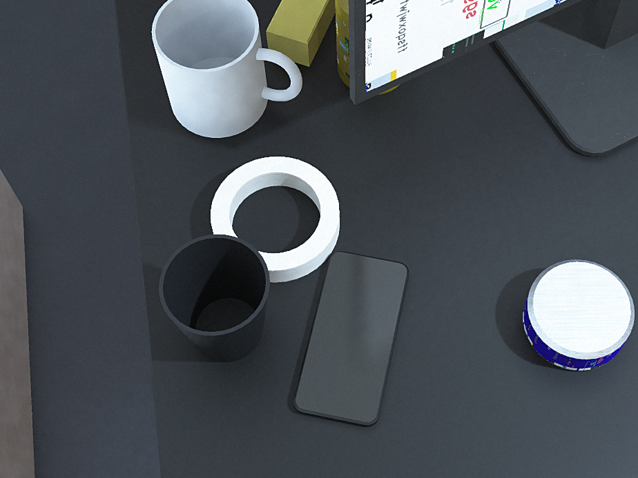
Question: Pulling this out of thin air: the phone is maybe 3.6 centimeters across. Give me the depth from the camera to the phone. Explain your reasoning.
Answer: Physical span ~ 6.8 cm
Edges: (310, 329), (394, 347)
Span in pixels = sqrt((394 - 310)**2 + (347 - 329)**2) = 86 px
Focal length ~ 1090 px
Distance from the camera = focal length * physical span / span in pixels = 1090 * 6.8 / 86 = 86.2 cm
